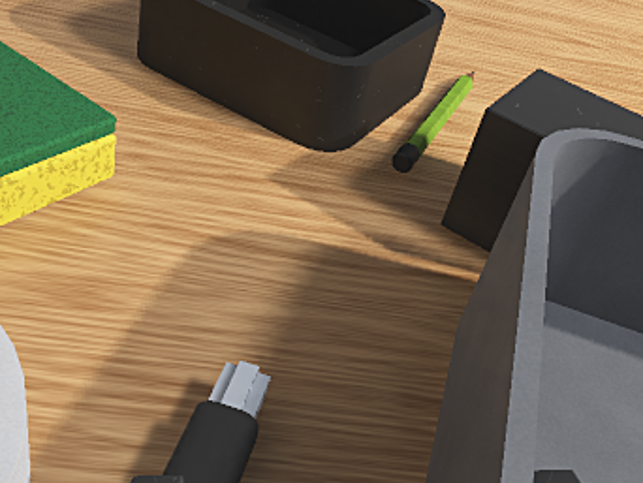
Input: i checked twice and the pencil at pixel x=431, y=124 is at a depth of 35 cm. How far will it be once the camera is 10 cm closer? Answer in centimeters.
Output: 25 cm
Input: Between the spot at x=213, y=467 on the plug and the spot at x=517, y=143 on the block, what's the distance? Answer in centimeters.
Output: 15.9 cm
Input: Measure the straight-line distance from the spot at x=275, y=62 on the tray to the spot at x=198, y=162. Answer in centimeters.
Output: 5.4 cm
